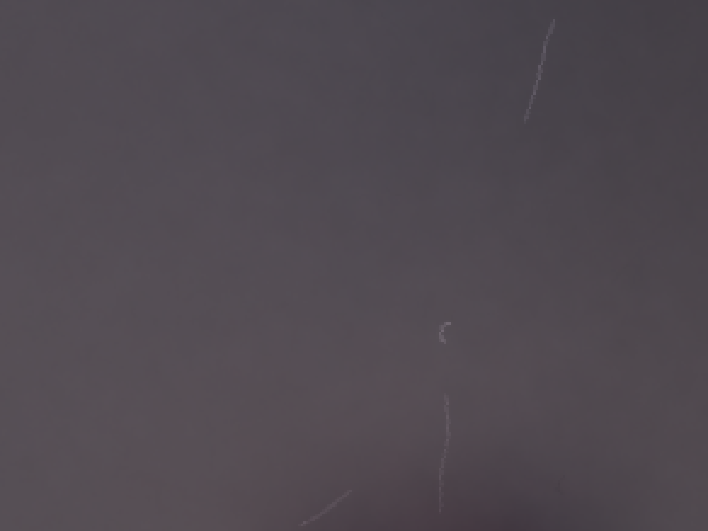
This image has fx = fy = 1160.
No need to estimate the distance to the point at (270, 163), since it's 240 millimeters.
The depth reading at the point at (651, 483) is 256 millimeters.
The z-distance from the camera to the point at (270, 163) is 240 millimeters.
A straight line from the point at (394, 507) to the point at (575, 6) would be 114 millimeters long.
